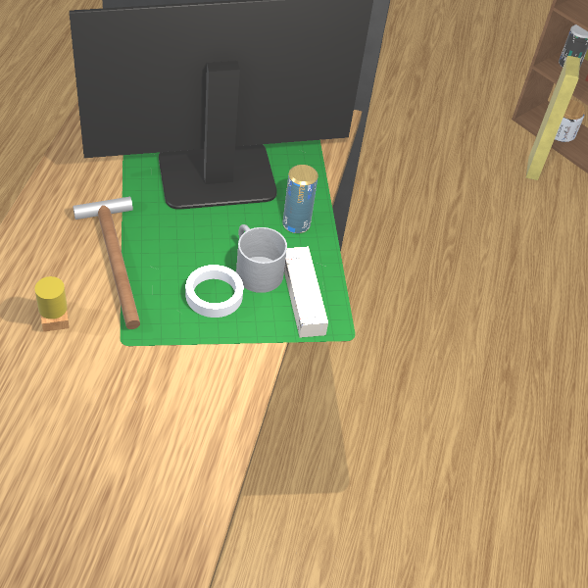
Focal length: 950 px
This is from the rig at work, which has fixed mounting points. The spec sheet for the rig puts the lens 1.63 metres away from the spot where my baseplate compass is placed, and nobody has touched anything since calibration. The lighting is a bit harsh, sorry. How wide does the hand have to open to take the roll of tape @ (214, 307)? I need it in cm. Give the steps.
Distance from the camera ≈ 166.5 cm
Opposite edges: (186, 291), (242, 291)
Size in pixels = 242 − 186 = 56 px
Physical size = distance from the camera × size in pixels / focal length = 166.5 × 56 / 950 = 9.8 cm
